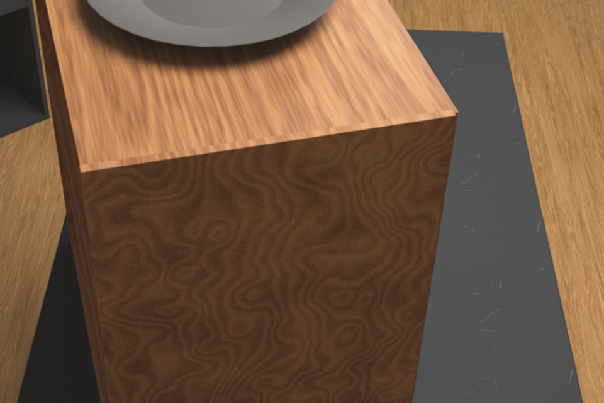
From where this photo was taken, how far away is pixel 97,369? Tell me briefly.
Pixel 97,369 is at a depth of 128 centimetres.

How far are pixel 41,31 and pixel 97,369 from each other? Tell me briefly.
Between pixel 41,31 and pixel 97,369, the distance is 39 centimetres.

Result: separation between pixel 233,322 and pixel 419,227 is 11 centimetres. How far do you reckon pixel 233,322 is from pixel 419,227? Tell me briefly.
The Euclidean distance from pixel 233,322 to pixel 419,227 measures 11 centimetres.

